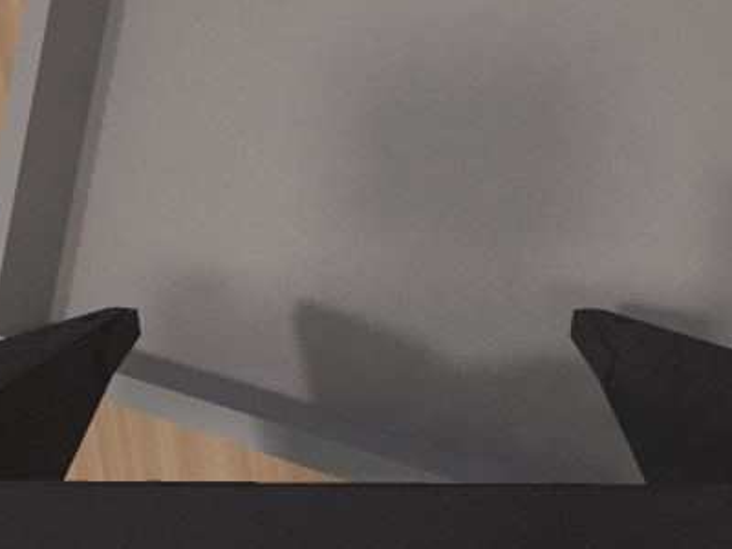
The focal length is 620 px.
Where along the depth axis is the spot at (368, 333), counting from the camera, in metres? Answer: about 0.156 meters
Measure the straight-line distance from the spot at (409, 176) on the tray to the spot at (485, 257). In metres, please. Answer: about 0.027 meters
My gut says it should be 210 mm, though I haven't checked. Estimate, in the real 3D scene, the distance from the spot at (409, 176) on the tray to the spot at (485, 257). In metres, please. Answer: about 0.027 meters
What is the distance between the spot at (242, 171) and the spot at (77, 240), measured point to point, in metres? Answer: about 0.055 meters
